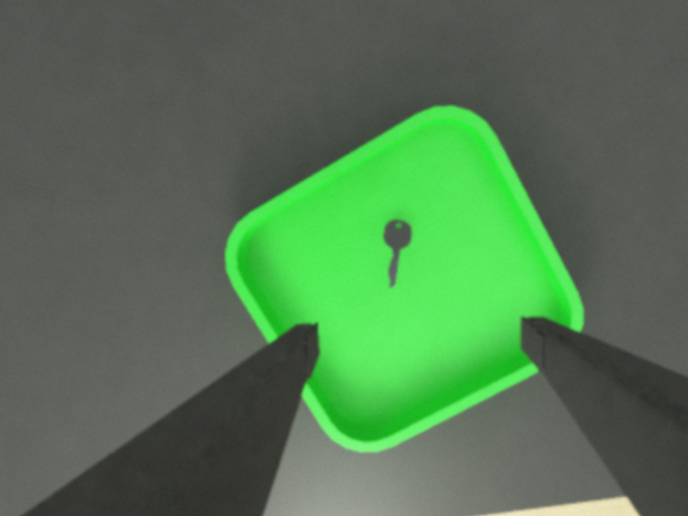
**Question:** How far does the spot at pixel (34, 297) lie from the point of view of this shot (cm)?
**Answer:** 36.9 cm.

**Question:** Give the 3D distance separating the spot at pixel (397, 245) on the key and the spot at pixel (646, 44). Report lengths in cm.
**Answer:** 22.7 cm.

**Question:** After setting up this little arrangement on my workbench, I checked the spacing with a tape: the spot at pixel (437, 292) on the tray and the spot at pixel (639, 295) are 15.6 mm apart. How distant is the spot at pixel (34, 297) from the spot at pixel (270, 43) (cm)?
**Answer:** 27.4 cm.

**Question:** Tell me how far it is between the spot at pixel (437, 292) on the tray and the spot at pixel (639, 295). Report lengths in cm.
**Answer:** Roughly 15.6 cm. The 15.6 mm figure must have the wrong number or unit.

